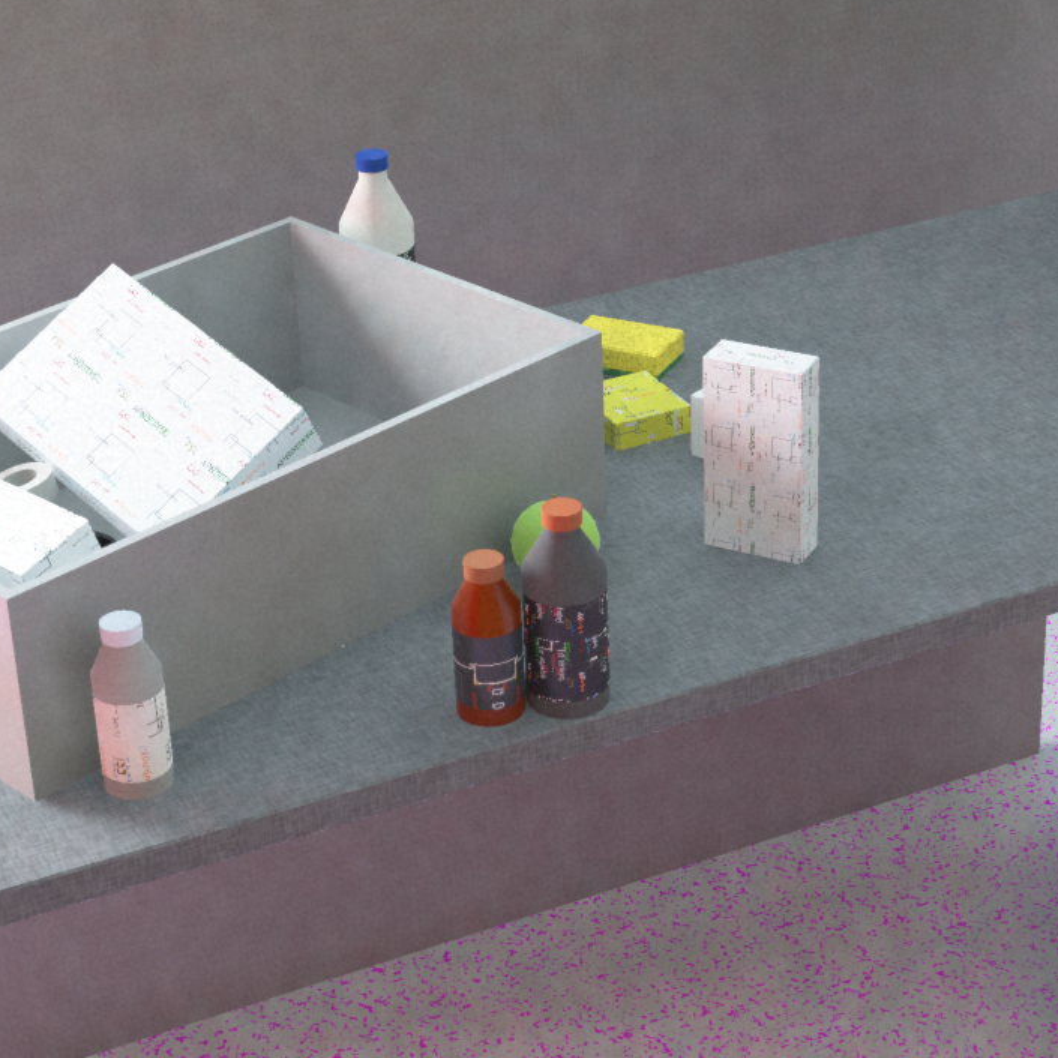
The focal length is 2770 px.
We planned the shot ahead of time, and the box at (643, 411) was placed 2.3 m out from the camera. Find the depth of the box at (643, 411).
2.3 m
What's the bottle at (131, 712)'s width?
~0.05 m
